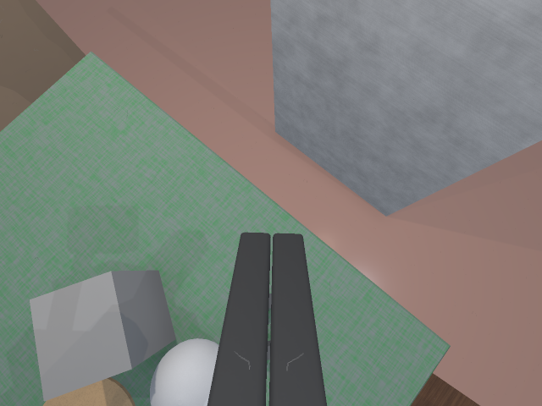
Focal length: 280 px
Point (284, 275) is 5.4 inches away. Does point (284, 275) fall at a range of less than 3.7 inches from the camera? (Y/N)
N
